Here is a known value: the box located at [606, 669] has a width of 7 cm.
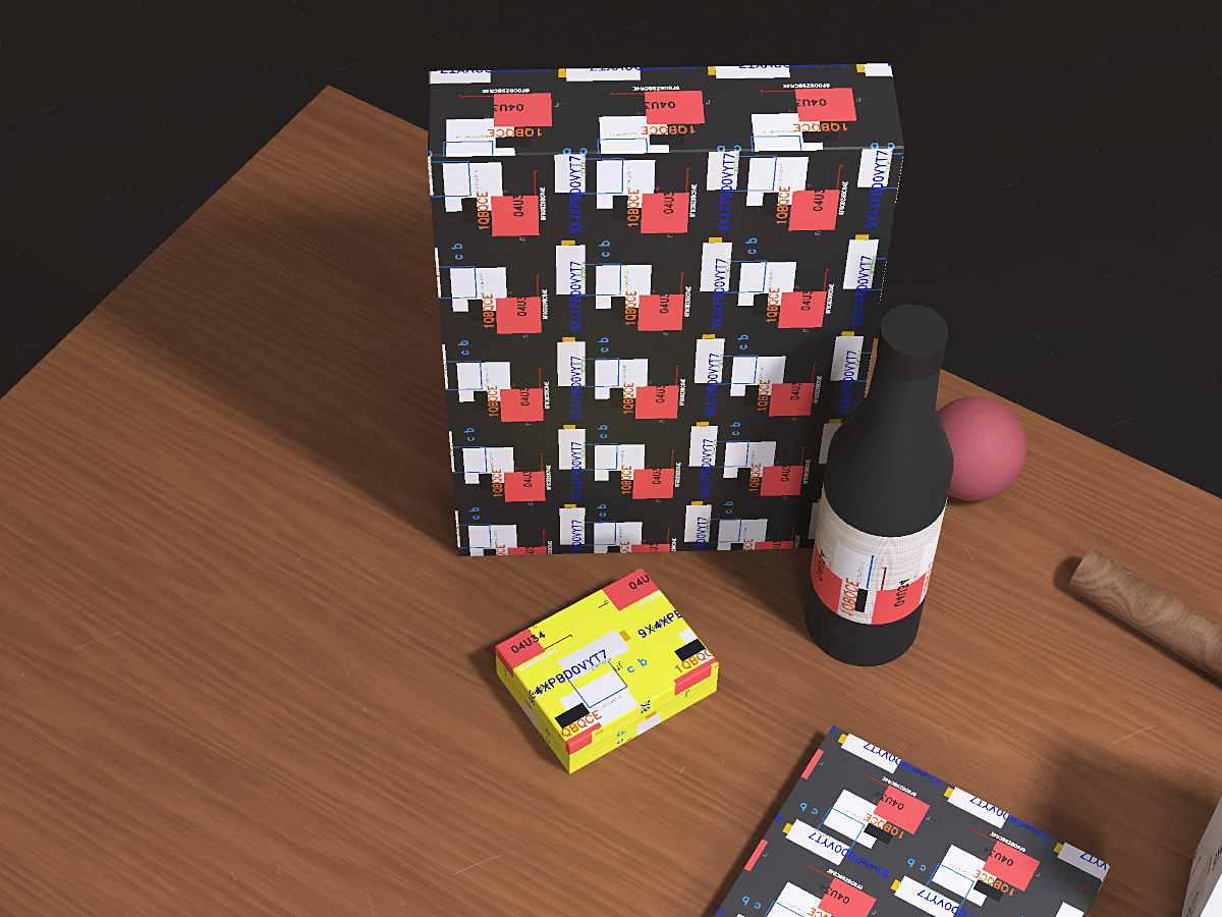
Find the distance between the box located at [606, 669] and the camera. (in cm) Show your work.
Actual size = 7.0 cm (from the question)
Endpoints: (525, 713), (686, 622)
Size in pixels = √((686 - 525)² + (713 - 622)²) = 185 px
Focal length ≈ 2180 px
Distance from the camera = focal length · actual size / size in pixels = 2180 · 7.0 / 185 = 82.5 cm
